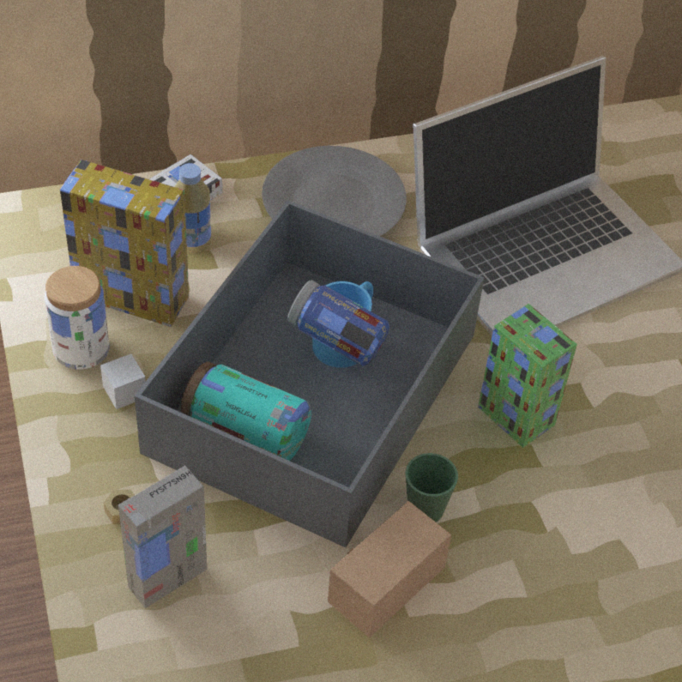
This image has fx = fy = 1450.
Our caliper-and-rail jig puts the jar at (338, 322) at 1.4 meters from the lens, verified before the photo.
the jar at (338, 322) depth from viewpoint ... 1.4 meters
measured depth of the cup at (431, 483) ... 1.4 meters
